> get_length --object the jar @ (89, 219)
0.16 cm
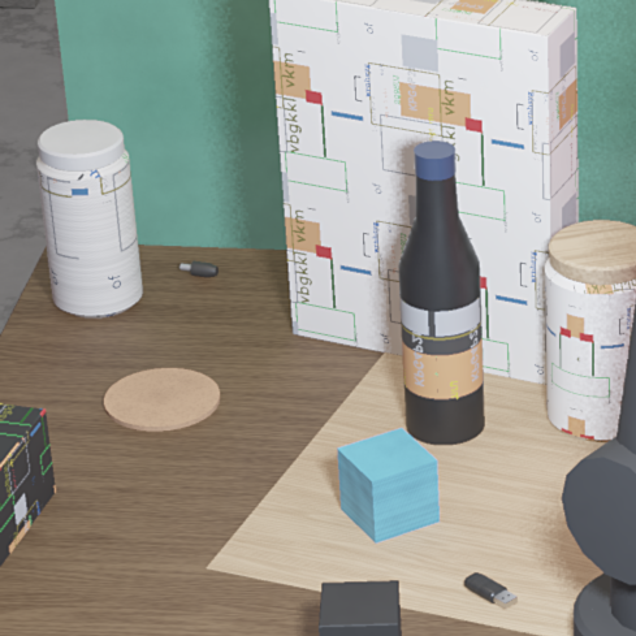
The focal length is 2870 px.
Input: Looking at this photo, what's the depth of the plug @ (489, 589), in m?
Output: It's roughly 1.98 meters from the lens.
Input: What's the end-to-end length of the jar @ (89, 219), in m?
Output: 0.16 cm can't be right. It looks like about 0.16 meters.
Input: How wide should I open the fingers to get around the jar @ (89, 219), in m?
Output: Around 0.07 meters across.
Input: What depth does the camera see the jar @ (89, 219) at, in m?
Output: Roughly 2.27 meters.
